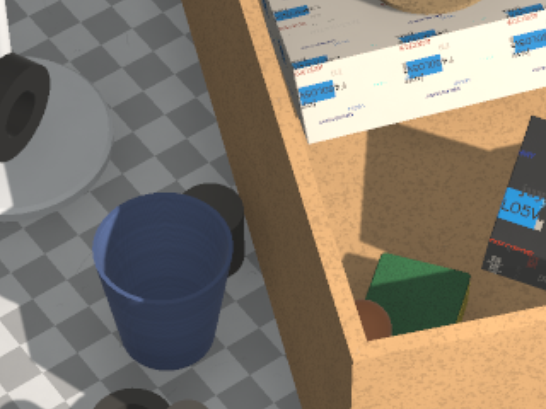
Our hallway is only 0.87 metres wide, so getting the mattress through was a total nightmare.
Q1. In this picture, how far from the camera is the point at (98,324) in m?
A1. 1.75

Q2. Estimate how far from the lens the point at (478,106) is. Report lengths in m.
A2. 1.87

